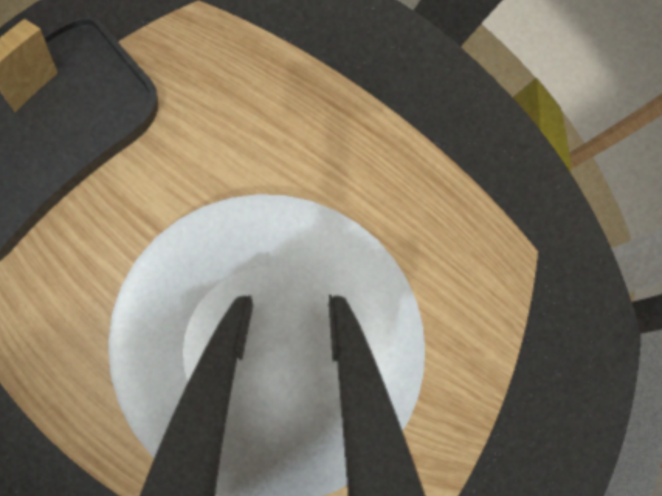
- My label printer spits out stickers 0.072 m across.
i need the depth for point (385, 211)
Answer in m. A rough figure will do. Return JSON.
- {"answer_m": 0.2}
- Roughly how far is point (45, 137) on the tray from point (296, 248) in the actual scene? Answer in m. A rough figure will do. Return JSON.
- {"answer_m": 0.21}
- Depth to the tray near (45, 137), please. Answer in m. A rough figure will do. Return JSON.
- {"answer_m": 0.12}
